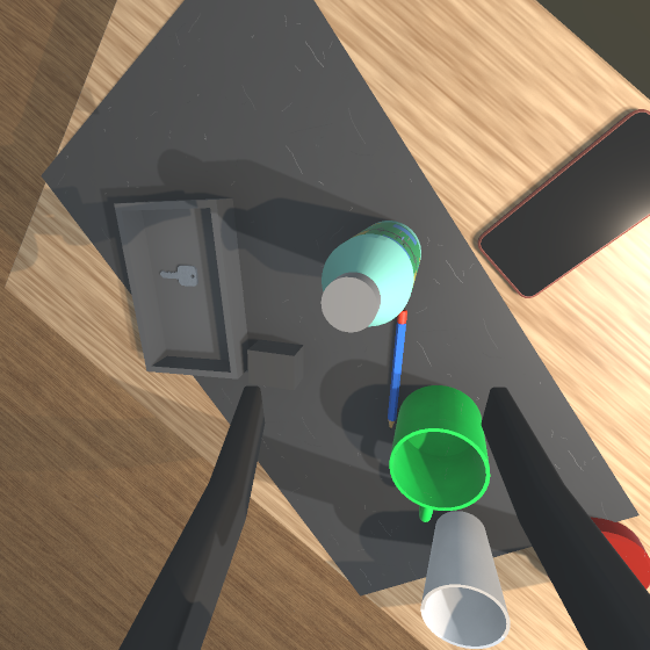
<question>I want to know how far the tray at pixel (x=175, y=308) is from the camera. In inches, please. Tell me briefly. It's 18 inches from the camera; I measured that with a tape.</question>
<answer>The depth is 18 inches.</answer>
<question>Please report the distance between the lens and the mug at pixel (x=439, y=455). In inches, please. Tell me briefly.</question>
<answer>It's 16.9 inches away.</answer>
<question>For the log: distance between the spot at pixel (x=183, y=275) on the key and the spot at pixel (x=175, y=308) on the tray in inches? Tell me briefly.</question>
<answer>I get 1.6 inches.</answer>
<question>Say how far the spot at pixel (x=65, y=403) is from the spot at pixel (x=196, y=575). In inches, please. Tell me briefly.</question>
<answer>Straight line: 74.2 inches.</answer>
